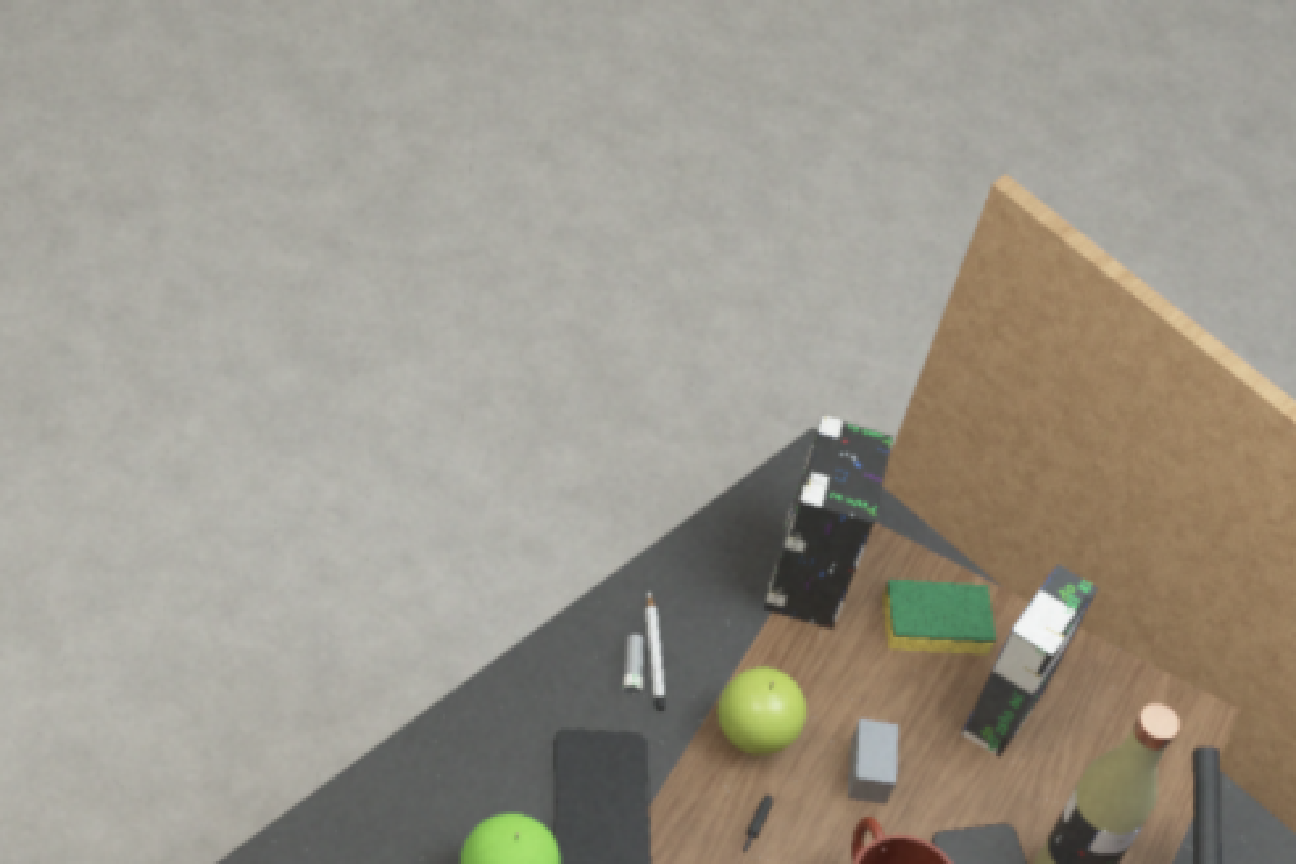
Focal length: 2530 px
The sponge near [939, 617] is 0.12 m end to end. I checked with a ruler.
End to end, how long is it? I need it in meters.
0.12 m
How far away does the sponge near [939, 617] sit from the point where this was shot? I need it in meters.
Roughly 2.74 m
